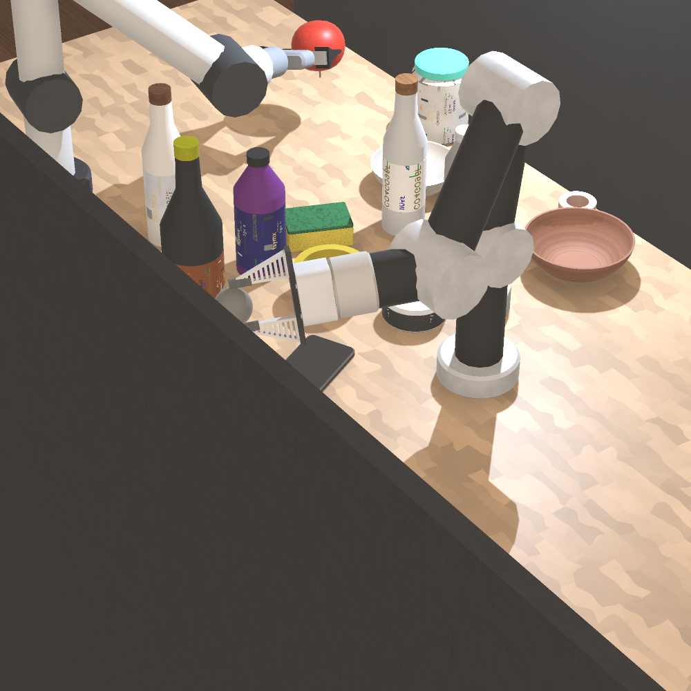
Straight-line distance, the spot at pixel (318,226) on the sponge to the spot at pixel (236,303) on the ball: 1.8 feet.
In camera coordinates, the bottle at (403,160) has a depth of 7.9 feet.
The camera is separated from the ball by 6.2 feet.
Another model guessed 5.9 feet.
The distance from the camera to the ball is 6.2 feet.
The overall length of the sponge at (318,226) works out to 0.3 feet.
